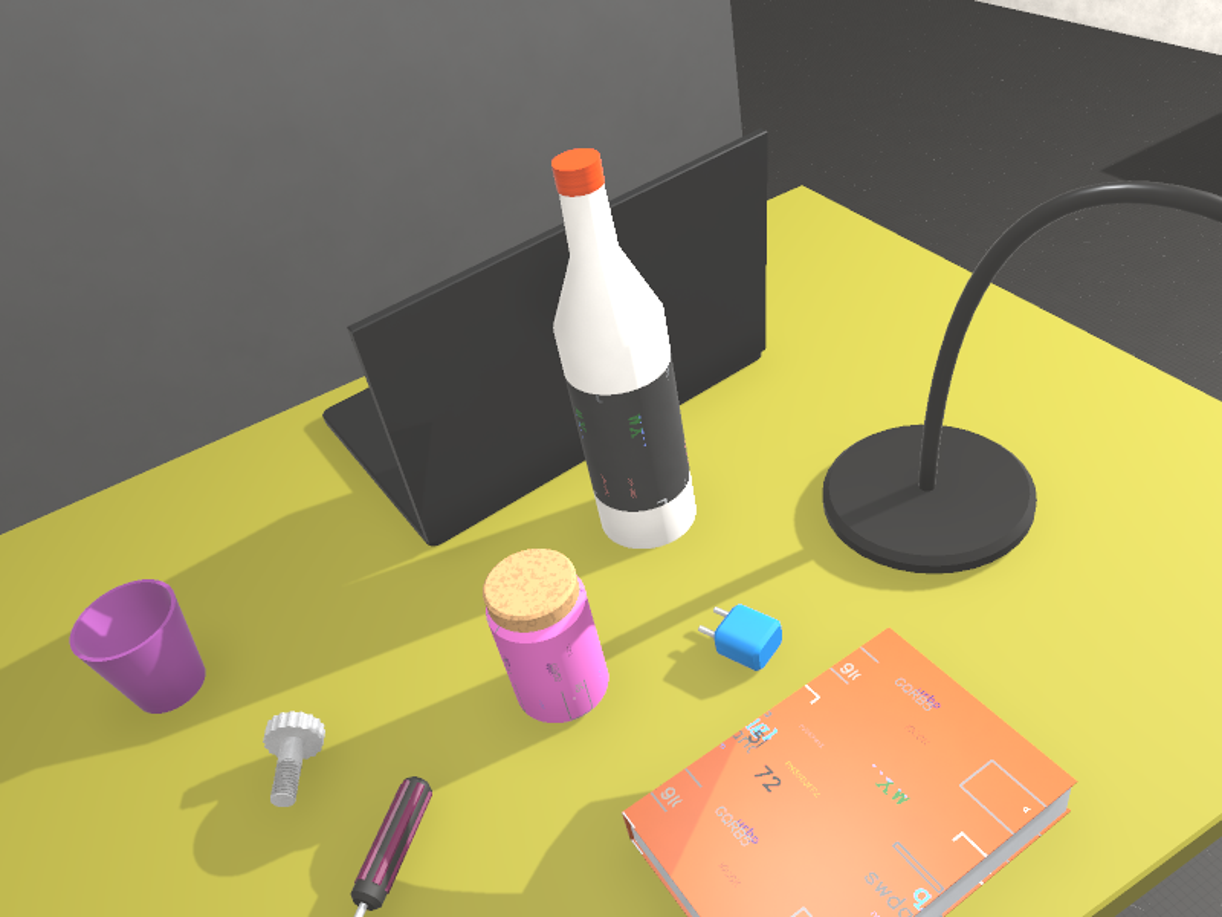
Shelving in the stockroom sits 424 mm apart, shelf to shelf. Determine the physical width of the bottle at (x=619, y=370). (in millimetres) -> around 73 mm
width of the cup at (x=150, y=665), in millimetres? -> around 68 mm
